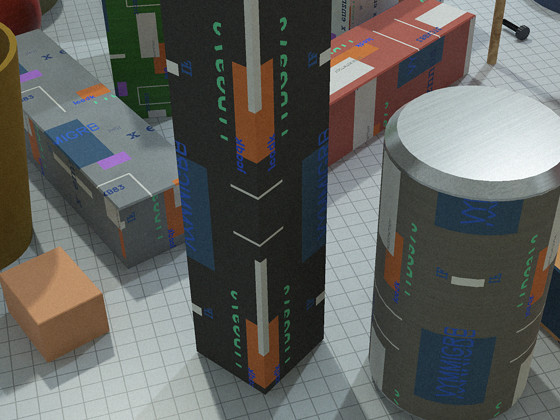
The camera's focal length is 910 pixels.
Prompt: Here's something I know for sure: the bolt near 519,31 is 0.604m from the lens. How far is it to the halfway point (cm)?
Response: 30.2 centimetres

